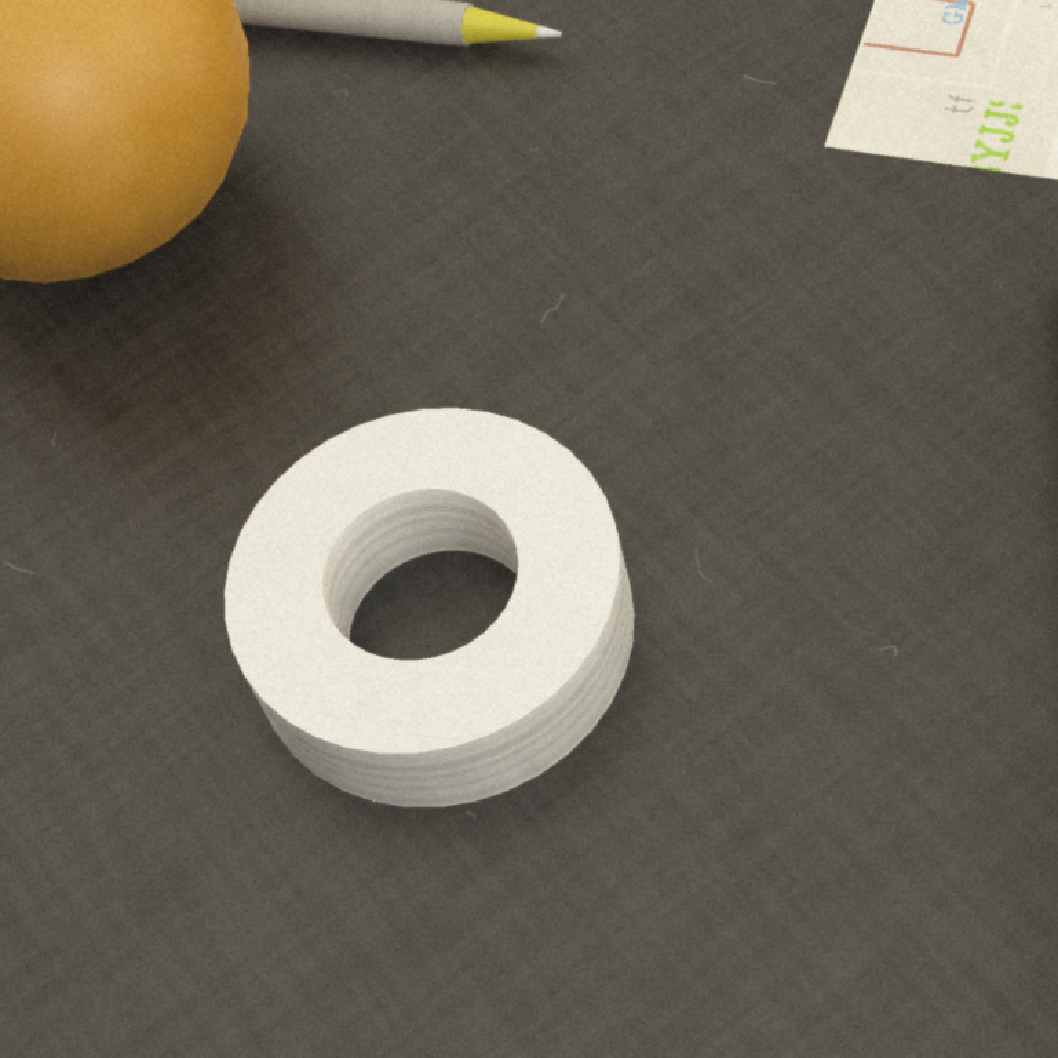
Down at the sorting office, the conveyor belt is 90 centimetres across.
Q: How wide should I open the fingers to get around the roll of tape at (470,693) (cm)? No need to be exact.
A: about 6 centimetres
